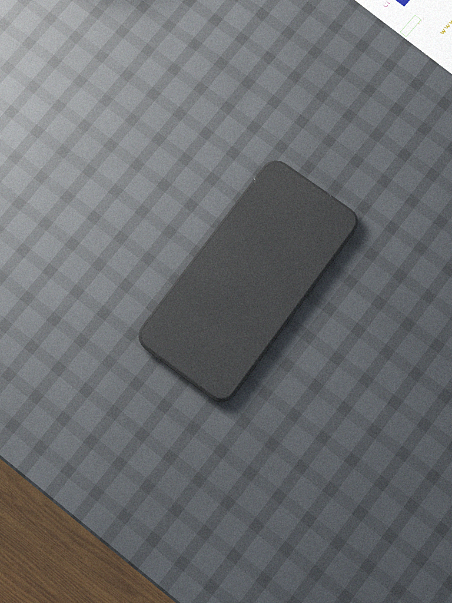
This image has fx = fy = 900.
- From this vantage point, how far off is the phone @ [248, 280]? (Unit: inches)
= 21.6
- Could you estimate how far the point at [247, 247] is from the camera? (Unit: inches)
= 21.7
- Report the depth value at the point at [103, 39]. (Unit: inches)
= 23.1
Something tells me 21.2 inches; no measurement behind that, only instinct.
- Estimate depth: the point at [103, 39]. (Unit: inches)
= 23.1
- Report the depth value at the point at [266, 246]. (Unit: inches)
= 21.7
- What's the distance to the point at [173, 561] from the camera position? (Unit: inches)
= 20.7
